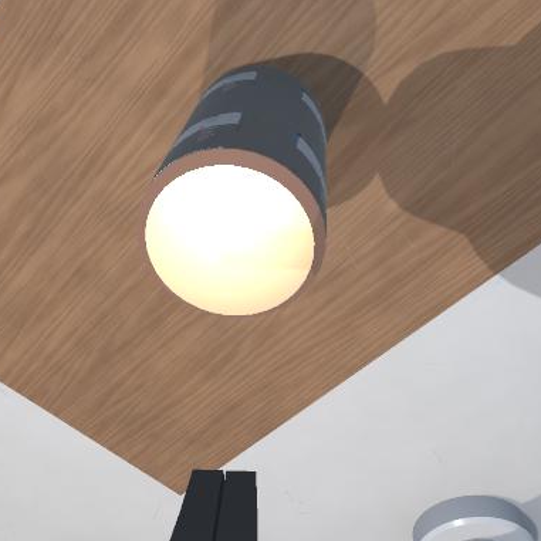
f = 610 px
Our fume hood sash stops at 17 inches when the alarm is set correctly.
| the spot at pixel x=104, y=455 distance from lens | 17.8 inches. |
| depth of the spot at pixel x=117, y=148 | 12.8 inches. |
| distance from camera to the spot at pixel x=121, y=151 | 12.8 inches. |
